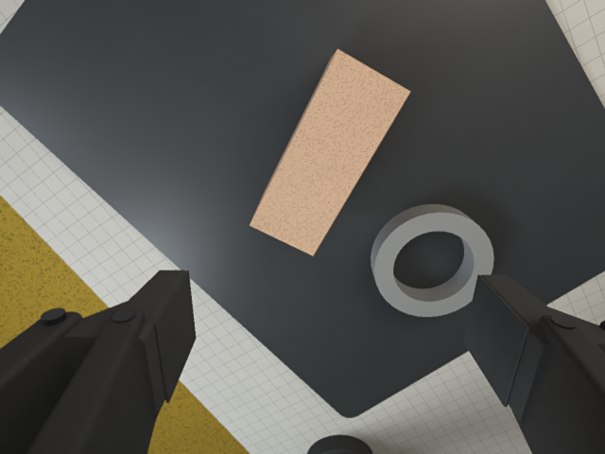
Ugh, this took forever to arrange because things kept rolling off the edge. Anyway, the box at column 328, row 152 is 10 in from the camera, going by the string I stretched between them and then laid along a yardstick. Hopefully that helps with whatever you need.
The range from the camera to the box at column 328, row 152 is 10 in.
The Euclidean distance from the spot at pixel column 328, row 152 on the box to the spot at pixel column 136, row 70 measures 8 in.
